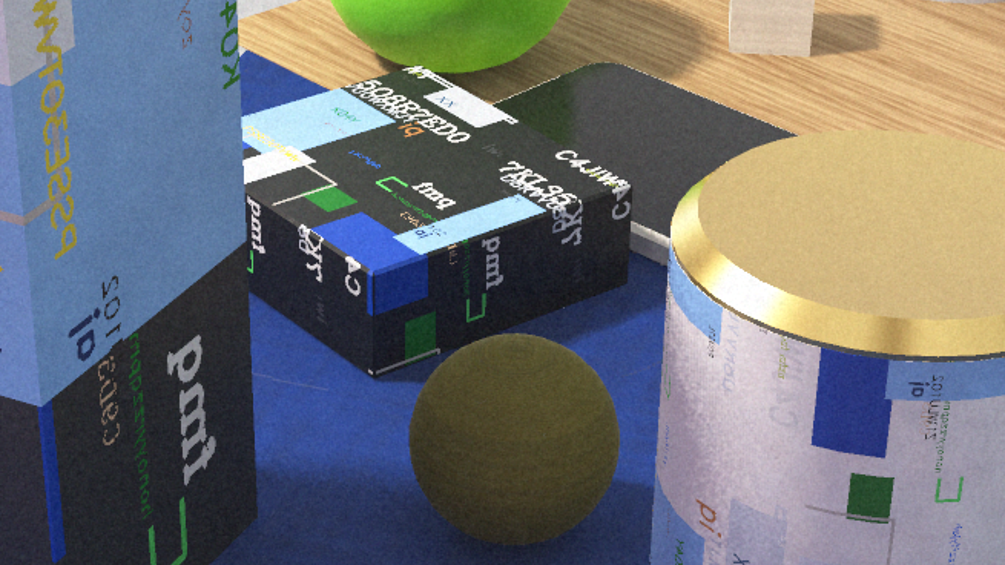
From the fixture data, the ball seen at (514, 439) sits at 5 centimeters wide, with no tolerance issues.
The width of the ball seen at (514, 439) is 5 centimeters.
